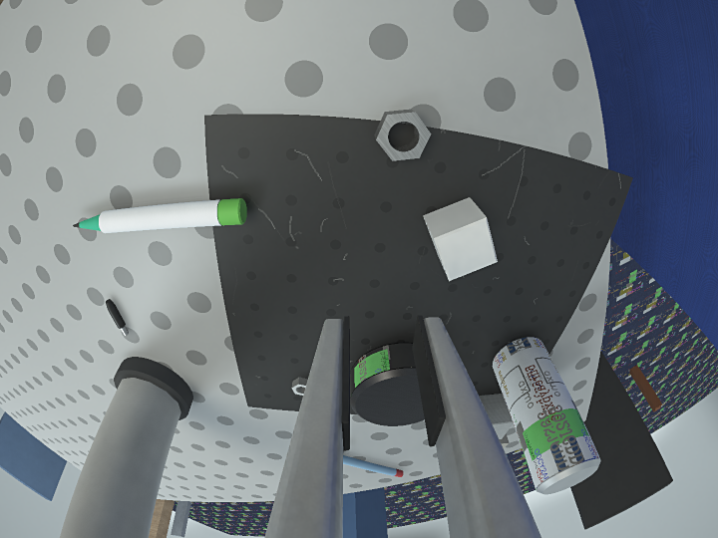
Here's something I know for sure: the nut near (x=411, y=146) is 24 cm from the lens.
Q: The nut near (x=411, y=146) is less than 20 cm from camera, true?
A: No
